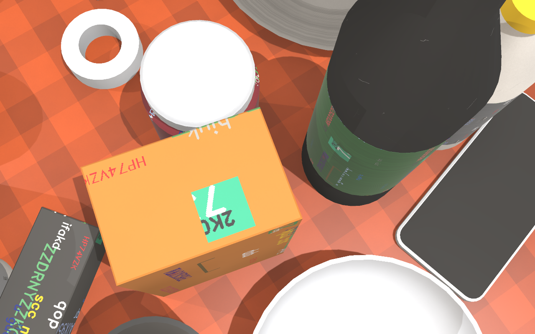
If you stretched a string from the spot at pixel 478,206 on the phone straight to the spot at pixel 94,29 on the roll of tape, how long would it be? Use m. 0.318 meters
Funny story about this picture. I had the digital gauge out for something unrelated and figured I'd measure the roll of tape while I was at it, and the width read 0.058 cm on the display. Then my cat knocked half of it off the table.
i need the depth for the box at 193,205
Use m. 0.282 meters
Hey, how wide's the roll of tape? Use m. I think there's been a mix-up: it looks like 0.058 meters, not 0.058 cm.
